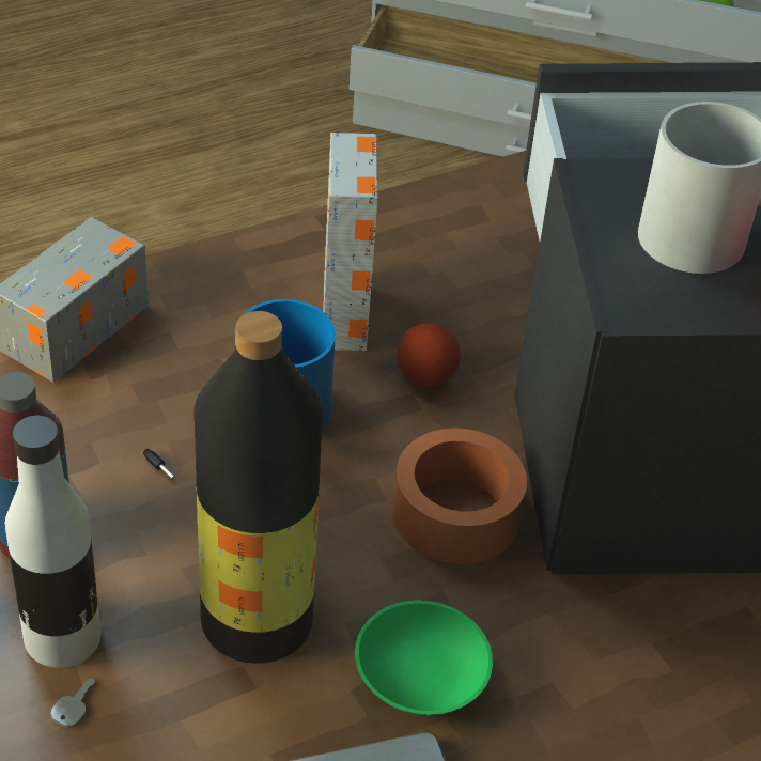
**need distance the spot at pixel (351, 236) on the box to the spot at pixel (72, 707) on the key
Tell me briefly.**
It comes to 46.3 cm.

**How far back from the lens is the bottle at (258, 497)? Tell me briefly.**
Approximately 108.4 cm.

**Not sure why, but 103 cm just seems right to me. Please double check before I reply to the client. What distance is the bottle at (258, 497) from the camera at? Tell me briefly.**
108.4 cm.

